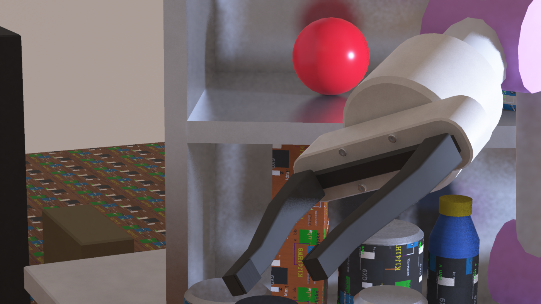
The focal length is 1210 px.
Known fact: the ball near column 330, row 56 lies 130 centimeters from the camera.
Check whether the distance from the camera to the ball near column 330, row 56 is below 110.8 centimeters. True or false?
False
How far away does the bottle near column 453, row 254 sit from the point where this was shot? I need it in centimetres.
About 140.7 centimeters
